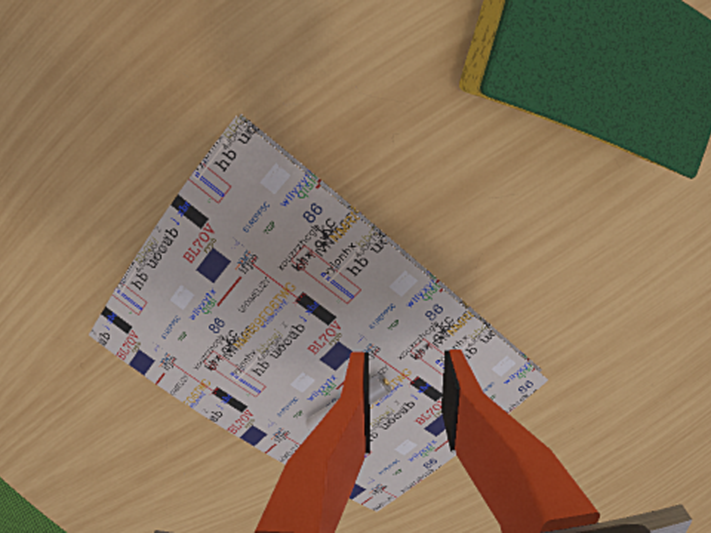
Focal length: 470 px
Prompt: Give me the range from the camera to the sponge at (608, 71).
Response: 135mm

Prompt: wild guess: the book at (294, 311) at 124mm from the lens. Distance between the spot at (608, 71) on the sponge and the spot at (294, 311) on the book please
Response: 154mm

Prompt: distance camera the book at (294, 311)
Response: 200mm

